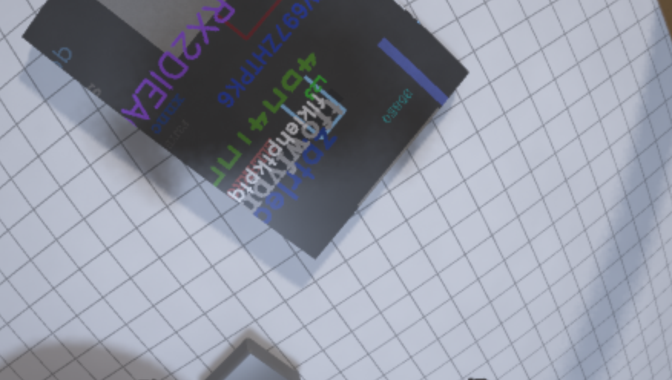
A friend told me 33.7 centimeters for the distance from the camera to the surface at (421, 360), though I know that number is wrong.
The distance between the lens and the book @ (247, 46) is 24.3 centimeters.
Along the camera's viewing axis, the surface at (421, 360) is 32.3 centimeters out.
